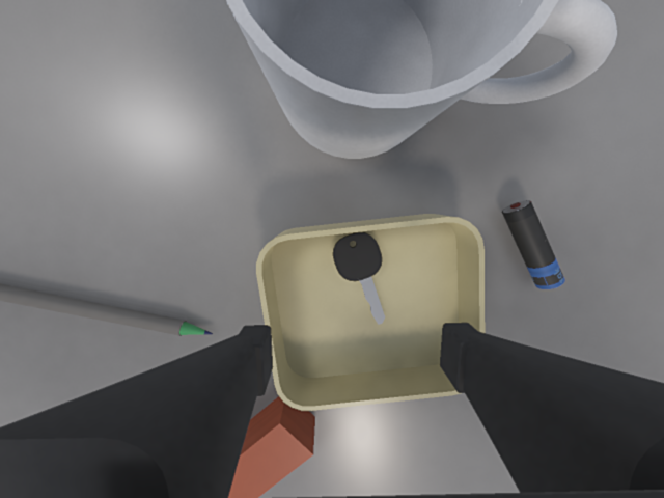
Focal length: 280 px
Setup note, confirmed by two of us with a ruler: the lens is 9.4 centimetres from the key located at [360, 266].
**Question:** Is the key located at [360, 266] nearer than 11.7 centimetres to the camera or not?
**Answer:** Yes

